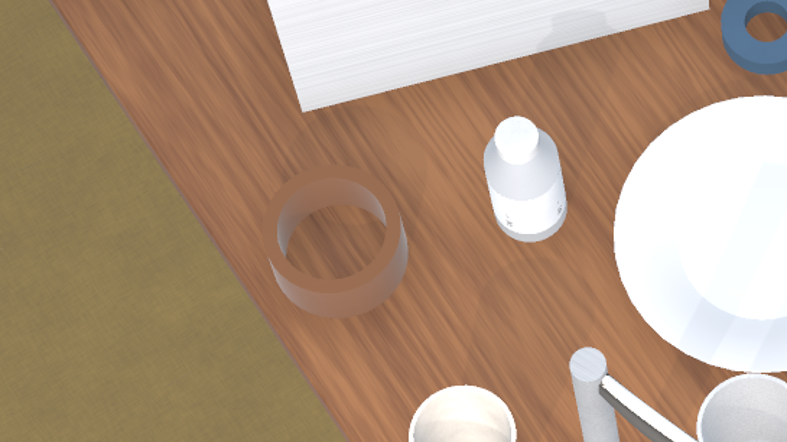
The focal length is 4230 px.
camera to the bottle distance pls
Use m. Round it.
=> 2.9 m
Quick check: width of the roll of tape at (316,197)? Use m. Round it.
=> 0.1 m
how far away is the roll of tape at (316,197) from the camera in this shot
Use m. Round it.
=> 3 m
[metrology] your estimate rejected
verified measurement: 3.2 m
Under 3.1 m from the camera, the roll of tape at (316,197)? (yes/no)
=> no
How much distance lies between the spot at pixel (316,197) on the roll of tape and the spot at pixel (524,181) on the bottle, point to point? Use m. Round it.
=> 0.2 m
